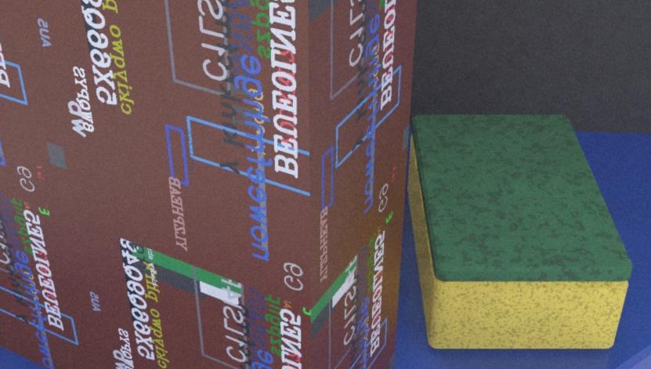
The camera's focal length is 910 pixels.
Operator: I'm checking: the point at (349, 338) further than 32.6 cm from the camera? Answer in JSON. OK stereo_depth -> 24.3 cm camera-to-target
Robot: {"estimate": false}
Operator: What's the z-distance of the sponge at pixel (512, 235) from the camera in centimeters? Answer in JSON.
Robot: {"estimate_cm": 29}
